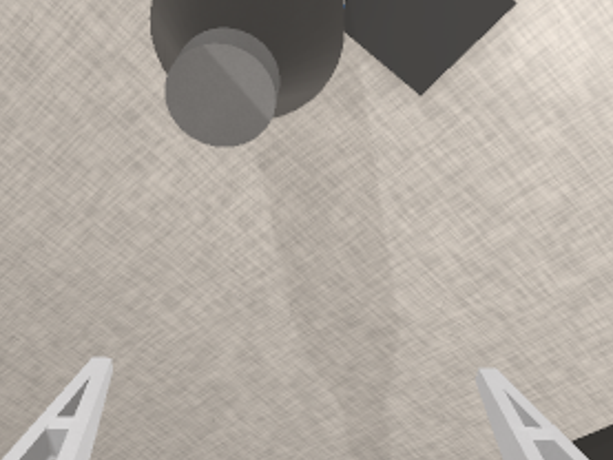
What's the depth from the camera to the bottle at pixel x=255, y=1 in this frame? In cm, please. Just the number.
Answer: 17
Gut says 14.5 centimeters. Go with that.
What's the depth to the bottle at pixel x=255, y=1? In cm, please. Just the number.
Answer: 17
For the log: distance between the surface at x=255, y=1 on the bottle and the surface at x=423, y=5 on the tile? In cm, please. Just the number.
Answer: 17
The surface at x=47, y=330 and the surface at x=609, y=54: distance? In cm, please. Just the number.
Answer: 43.8
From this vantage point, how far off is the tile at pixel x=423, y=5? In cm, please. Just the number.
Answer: 31.2
